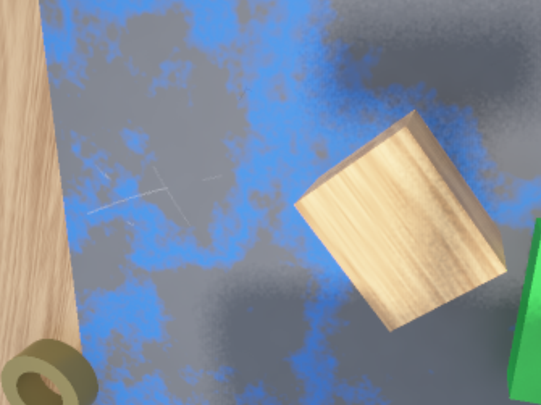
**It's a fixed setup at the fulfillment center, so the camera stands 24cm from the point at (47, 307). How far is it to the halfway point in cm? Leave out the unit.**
12

